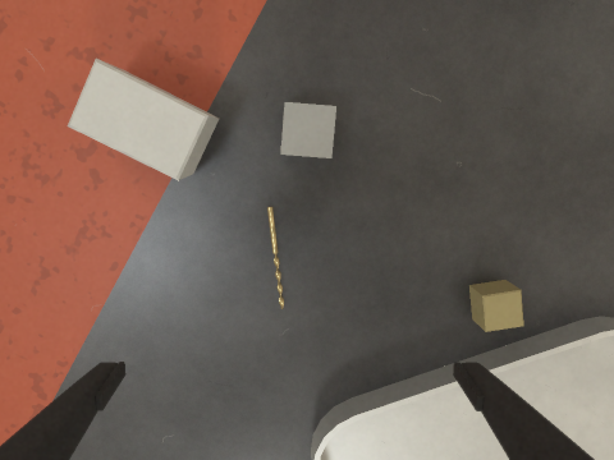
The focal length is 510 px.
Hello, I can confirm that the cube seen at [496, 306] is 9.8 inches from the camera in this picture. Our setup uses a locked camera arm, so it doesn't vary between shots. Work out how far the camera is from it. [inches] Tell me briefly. From what you told me, 9.8 inches.
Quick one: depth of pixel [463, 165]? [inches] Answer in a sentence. It's 10 inches away.
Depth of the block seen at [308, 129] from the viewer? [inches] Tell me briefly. 8.9 inches.
